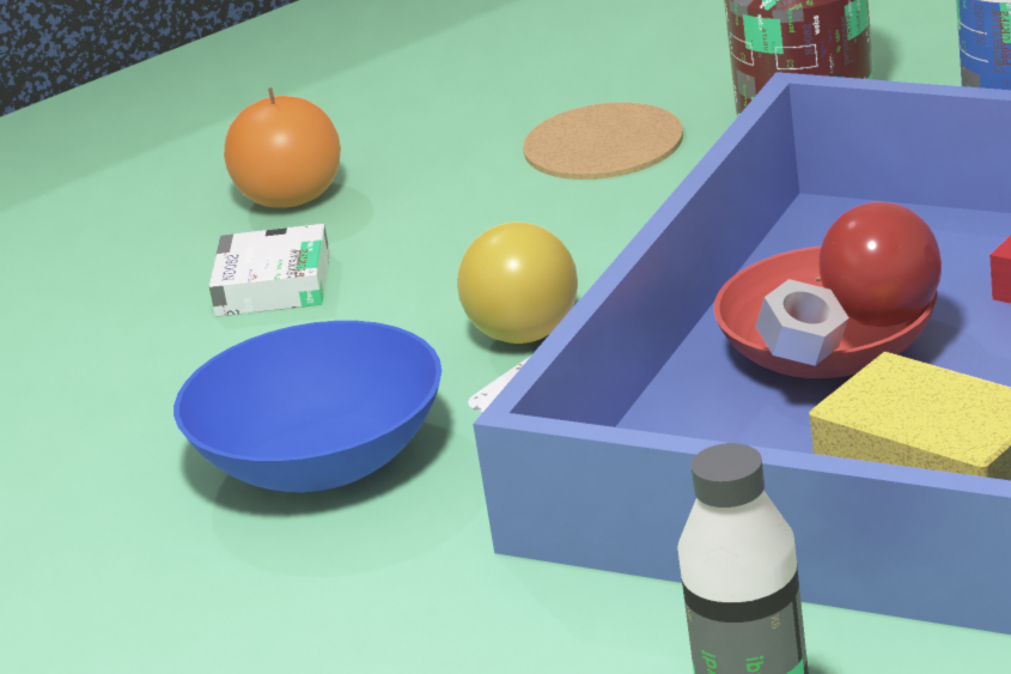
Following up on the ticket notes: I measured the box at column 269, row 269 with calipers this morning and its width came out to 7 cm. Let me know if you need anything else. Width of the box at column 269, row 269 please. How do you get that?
Real span = 7.0 cm (your figure)
No estimate is needed, so the answer is 7.0 cm.
